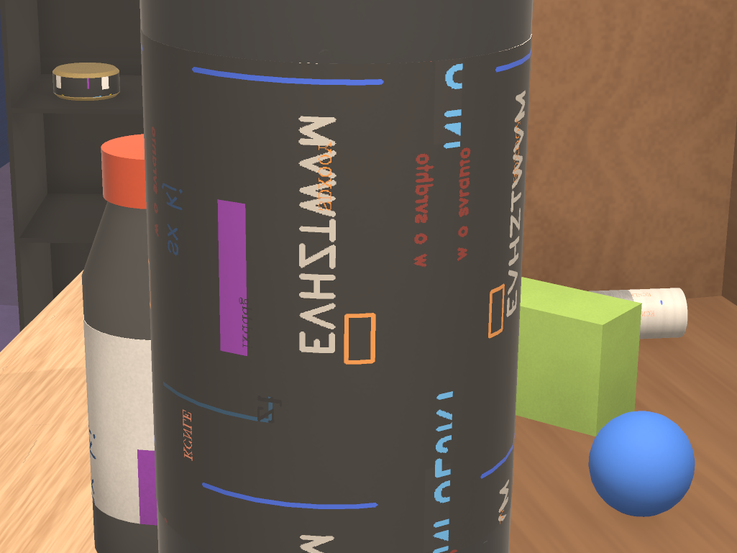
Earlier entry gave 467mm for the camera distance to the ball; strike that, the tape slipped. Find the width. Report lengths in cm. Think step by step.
Depth ≈ 46.8 cm
Opposite edges: (594, 487), (688, 440)
Size in the image = sqrt((688 - 594)^2 + (487 - 440)^2) = 105 px
Focal length ≈ 1670 px
Real size = depth * size in the image / focal length = 46.8 * 105 / 1670 = 2.9 cm
